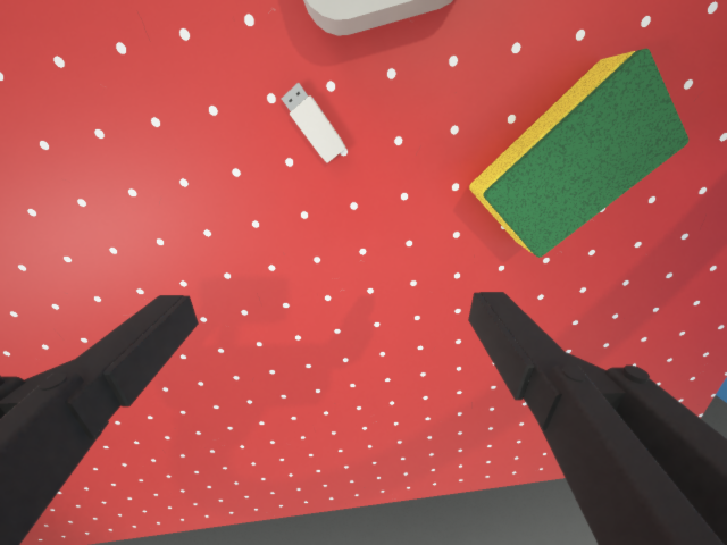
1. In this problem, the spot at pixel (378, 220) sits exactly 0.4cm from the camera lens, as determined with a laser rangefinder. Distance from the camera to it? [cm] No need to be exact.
About 21cm, going by the photo. Is 0.4cm a typo?
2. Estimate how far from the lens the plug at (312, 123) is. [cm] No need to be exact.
About 18cm
